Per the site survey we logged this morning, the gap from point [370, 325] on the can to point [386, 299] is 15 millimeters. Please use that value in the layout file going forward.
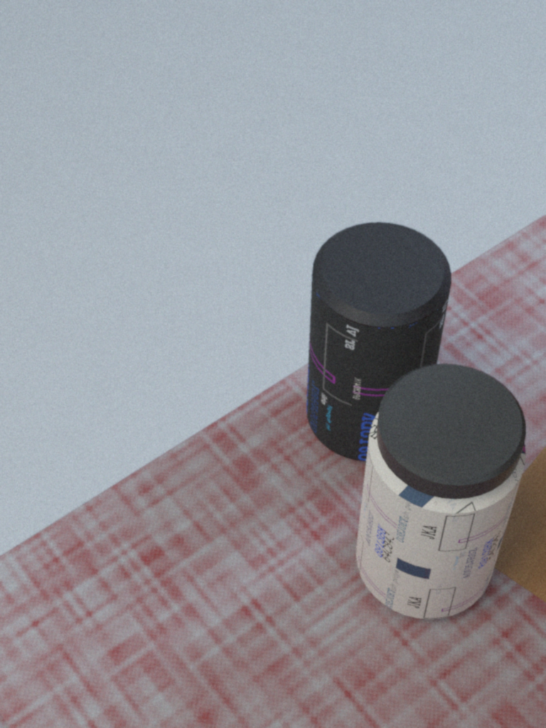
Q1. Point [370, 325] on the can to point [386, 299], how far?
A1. 15 millimeters

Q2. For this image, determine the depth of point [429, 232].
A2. 2067 millimeters

